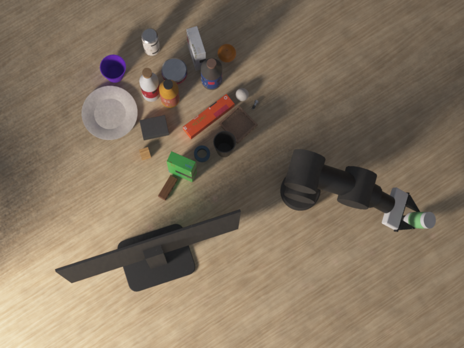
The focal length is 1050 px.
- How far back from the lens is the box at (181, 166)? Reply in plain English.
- The depth of the box at (181, 166) is 3.22m.
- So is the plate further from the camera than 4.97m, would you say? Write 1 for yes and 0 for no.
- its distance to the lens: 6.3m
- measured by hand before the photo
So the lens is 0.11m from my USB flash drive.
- 1
